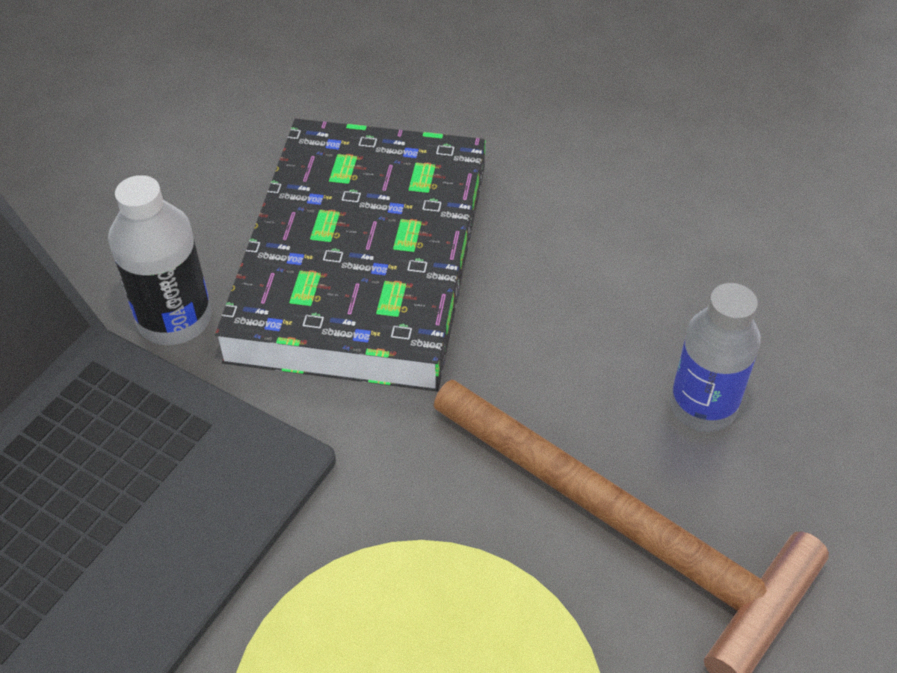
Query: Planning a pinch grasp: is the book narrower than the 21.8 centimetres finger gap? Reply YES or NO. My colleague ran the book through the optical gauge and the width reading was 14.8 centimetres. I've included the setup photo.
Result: YES.
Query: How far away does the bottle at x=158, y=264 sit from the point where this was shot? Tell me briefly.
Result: The camera is 71.1 centimetres from the bottle at x=158, y=264.
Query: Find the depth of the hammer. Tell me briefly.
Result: 65.8 centimetres.
